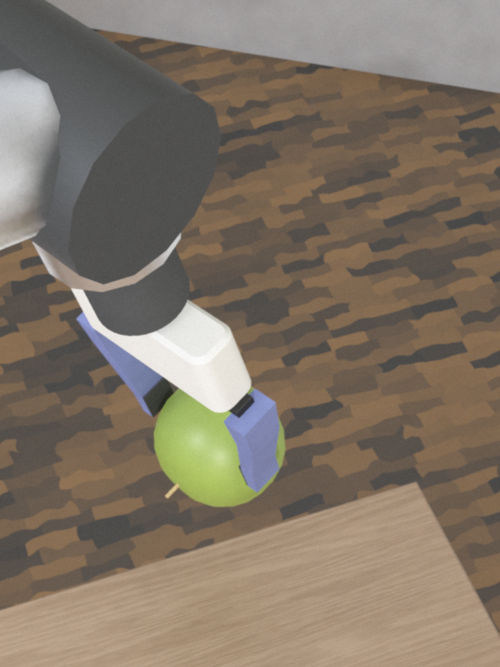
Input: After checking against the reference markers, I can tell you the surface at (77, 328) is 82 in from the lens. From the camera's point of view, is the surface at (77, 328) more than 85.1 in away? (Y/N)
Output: N
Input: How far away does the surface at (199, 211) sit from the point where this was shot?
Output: 88 in
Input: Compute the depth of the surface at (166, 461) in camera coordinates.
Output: 31.5 in
